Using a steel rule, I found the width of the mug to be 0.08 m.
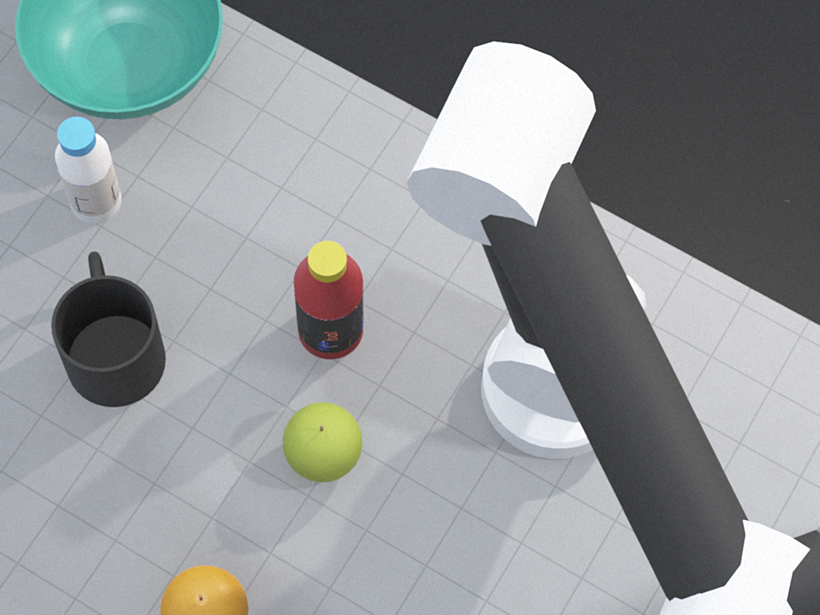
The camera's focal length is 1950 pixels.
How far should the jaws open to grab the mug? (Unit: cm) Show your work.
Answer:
Real size ≈ 8.0 cm (given)
No estimate is needed, so the answer is 8.0 cm.
